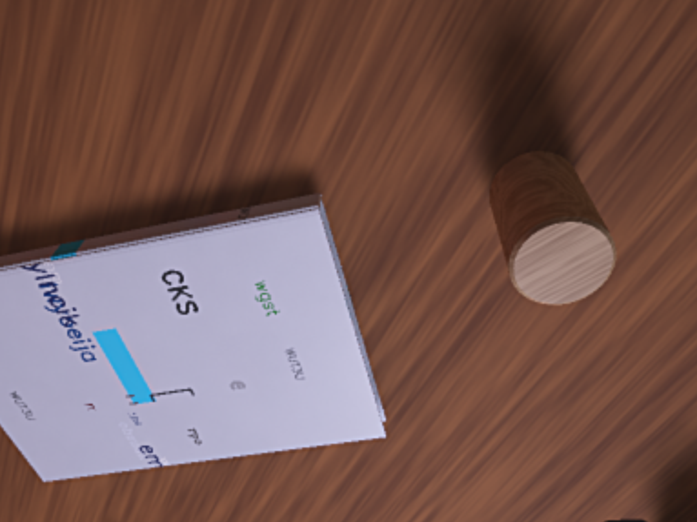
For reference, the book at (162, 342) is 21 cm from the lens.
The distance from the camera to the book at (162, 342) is 21 cm.
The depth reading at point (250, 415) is 23 cm.
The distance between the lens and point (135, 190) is 19 cm.
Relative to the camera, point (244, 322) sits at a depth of 20 cm.
